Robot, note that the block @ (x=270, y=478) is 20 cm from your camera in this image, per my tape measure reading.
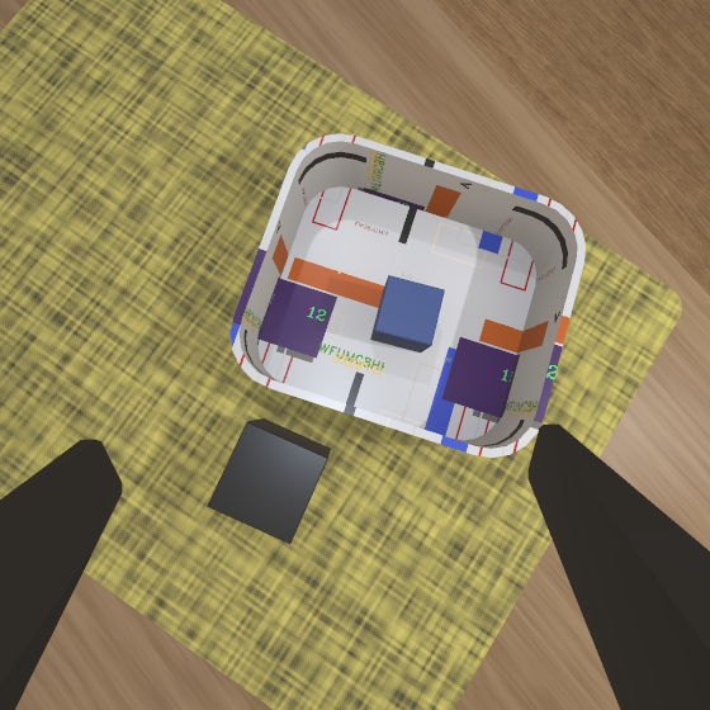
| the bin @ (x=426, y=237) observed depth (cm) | 26 |
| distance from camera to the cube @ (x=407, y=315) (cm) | 22 |
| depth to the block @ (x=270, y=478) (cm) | 20 |
